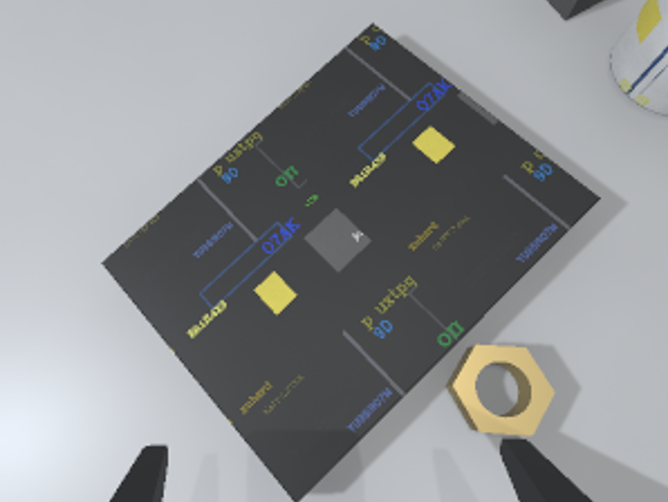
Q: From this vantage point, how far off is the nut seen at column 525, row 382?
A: 22.5 cm
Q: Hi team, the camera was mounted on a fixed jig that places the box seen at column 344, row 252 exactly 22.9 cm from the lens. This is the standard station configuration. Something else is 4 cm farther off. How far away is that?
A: 26.9 cm
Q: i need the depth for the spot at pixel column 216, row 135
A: 26.7 cm
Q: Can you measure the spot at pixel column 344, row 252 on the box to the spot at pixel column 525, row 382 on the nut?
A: 8.5 cm
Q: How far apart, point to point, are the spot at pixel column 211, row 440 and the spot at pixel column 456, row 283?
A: 12.1 cm
